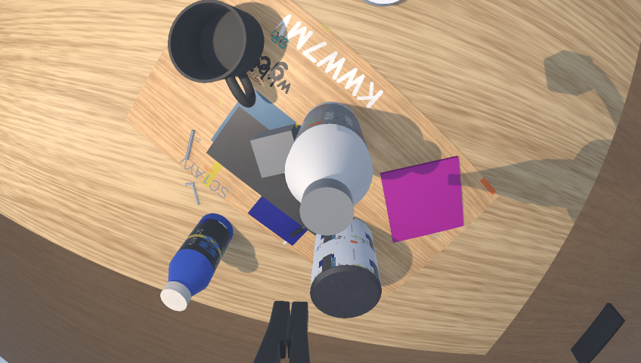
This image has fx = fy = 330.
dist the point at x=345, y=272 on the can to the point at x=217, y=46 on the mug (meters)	0.28
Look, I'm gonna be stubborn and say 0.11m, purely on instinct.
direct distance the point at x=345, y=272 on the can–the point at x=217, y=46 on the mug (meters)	0.28
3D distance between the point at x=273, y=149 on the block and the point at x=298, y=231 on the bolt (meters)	0.12
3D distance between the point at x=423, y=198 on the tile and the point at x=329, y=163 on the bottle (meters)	0.22
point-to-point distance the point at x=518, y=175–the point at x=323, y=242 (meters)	0.27
